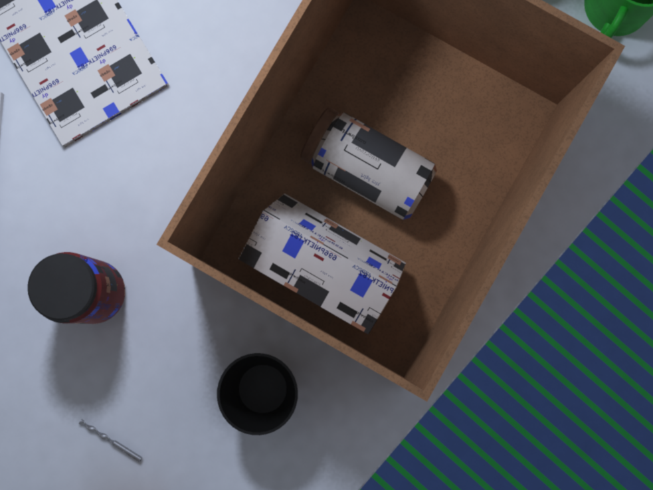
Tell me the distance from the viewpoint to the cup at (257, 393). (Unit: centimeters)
104.9
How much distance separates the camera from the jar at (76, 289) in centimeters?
92.7
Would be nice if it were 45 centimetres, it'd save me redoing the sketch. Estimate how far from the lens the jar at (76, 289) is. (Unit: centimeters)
92.7
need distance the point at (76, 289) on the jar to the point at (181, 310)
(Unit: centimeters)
16.5
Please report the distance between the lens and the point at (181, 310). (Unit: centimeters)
106.3
